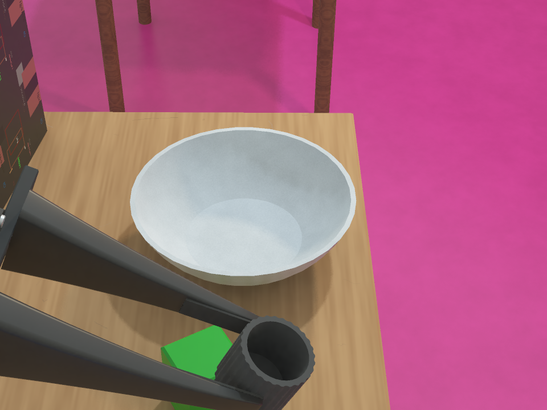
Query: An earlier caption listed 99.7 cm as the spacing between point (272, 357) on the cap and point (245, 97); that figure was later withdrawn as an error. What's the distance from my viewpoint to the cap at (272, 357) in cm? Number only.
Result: 37.1
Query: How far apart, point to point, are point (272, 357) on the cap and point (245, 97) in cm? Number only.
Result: 145.1
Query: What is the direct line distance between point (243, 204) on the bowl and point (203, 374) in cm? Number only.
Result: 16.7
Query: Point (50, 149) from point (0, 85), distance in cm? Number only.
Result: 8.1
